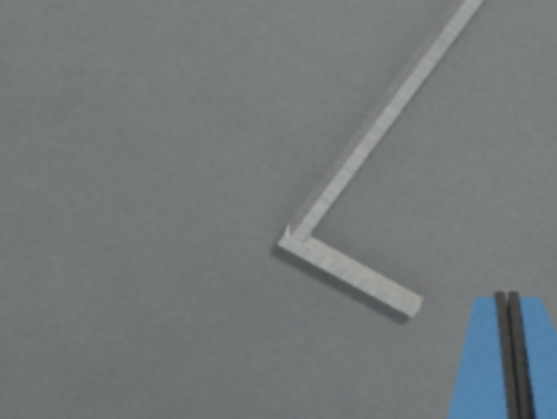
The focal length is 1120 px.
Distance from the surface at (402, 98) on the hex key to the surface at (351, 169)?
~1.6 centimeters
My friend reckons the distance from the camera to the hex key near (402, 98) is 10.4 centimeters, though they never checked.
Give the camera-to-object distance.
~19.2 centimeters
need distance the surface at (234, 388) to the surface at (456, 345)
~4.6 centimeters
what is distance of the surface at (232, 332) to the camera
~22.6 centimeters
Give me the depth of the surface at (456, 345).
~22.4 centimeters
